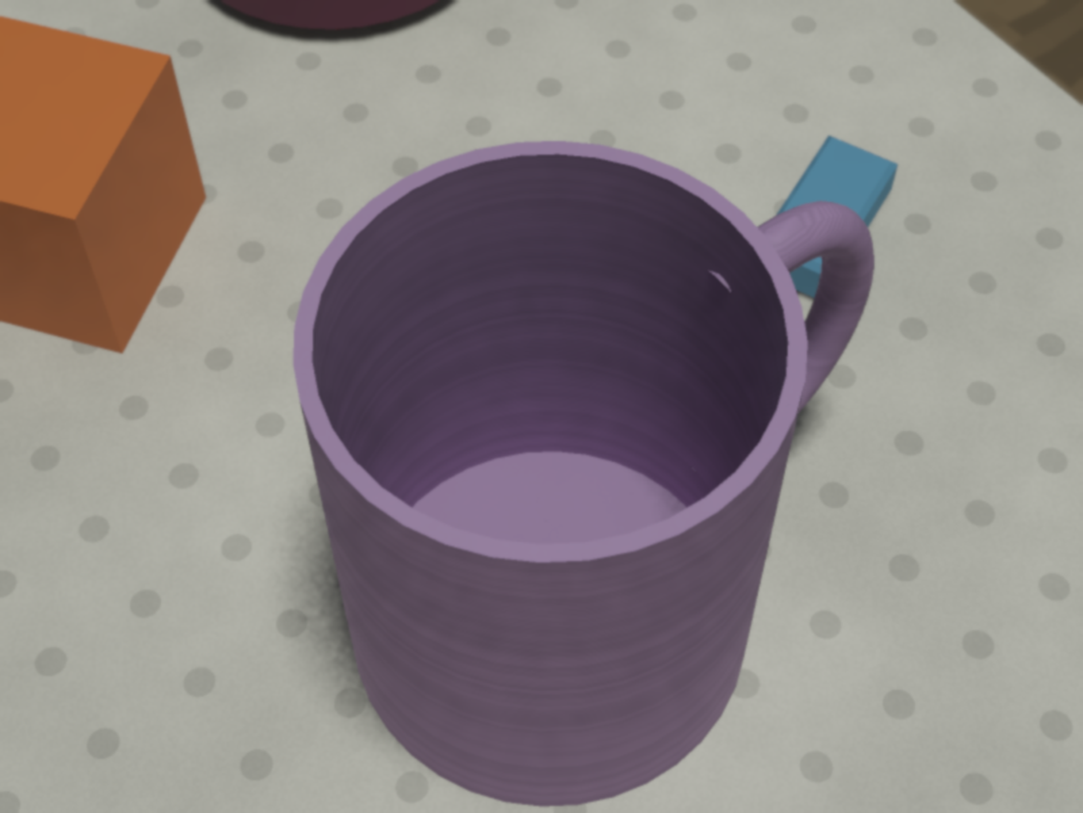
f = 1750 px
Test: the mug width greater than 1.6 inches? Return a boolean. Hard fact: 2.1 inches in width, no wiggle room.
true
